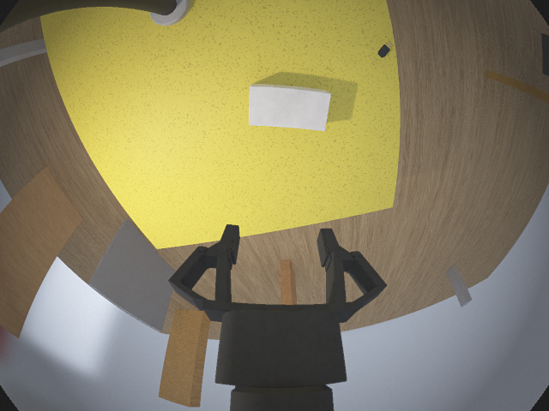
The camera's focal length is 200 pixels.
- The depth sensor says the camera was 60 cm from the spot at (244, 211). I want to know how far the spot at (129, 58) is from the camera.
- The distance from the camera to the spot at (129, 58) is 30 cm.
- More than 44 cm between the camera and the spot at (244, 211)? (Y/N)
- Y.
